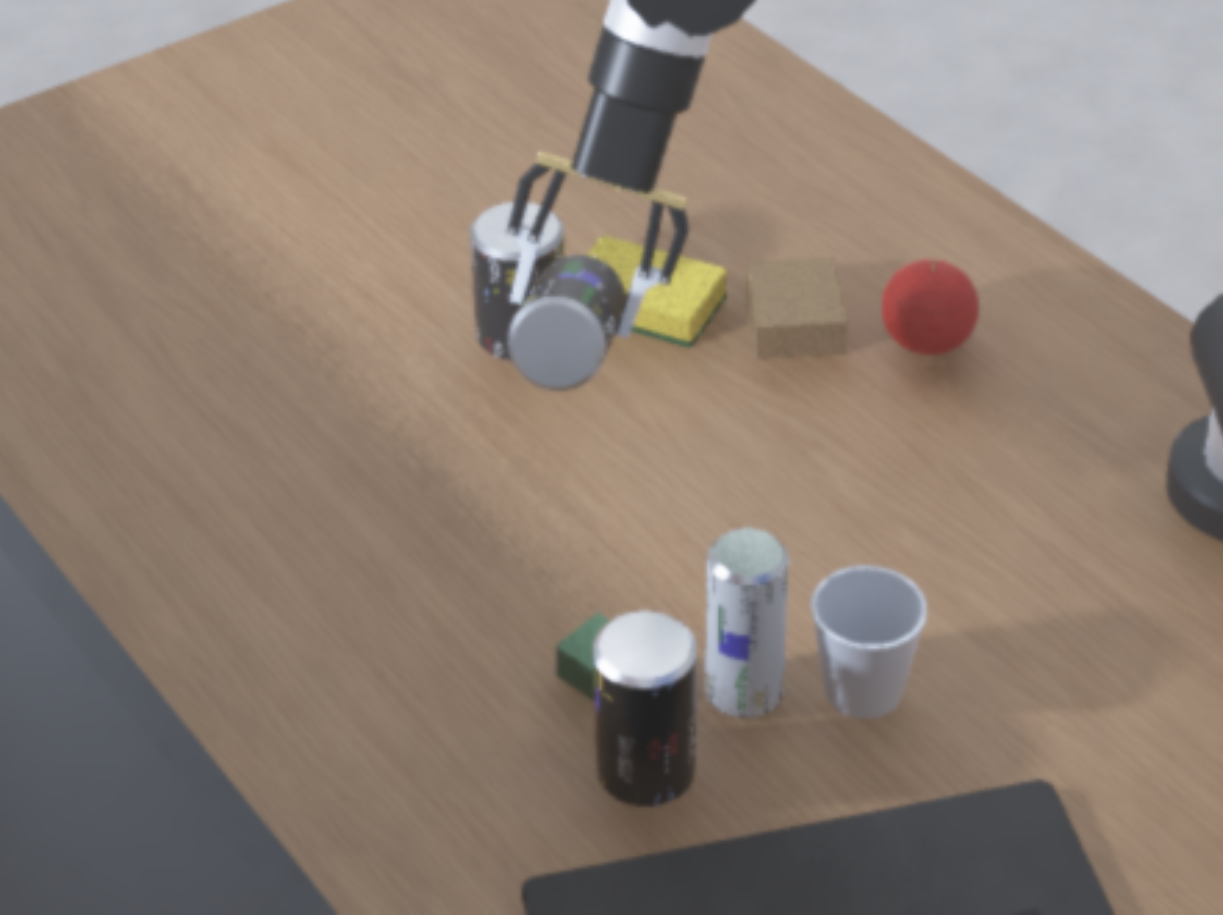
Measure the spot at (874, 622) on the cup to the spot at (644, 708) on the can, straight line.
0.7 ft
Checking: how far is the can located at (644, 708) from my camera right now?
5.3 ft
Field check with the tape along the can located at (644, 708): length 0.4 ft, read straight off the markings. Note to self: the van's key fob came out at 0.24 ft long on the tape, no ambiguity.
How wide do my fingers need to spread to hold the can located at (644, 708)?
0.2 ft
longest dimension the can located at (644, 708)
0.4 ft
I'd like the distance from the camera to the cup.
5.4 ft
